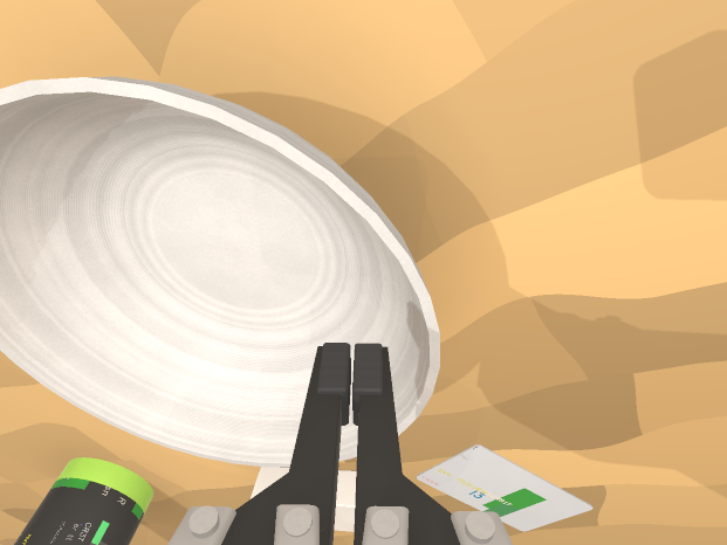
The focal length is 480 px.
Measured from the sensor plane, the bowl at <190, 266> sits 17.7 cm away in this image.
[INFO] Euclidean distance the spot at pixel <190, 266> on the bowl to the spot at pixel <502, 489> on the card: 19.2 cm
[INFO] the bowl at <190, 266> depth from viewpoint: 17.7 cm
